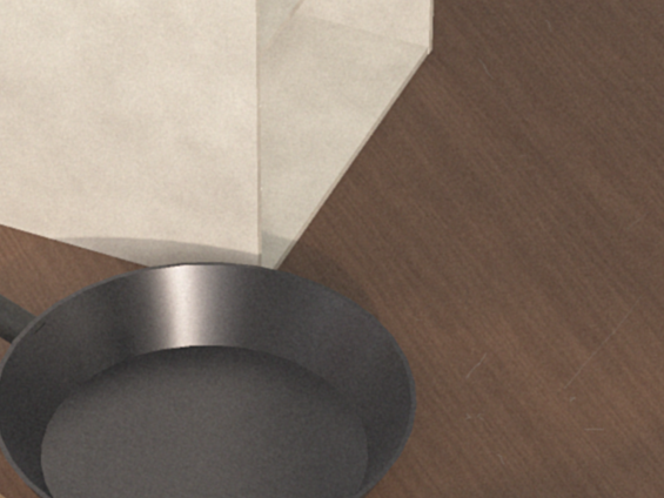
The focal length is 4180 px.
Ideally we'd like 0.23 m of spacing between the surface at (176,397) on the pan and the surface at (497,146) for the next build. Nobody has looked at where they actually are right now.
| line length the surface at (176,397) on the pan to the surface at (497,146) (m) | 0.31 |
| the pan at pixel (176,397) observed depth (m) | 2.41 |
